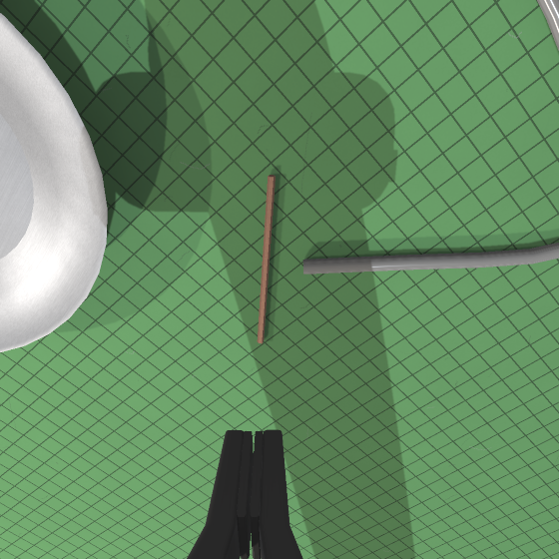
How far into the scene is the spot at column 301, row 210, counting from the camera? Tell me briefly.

Looks like 21 cm.

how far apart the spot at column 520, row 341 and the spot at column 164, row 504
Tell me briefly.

Around 22.3 cm.

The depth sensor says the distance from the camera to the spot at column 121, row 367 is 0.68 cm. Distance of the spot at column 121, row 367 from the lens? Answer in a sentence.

About 25.6 cm, going by the photo. Is 0.68 cm a typo?

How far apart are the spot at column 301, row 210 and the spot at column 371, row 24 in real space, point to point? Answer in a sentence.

I get 7.2 cm.

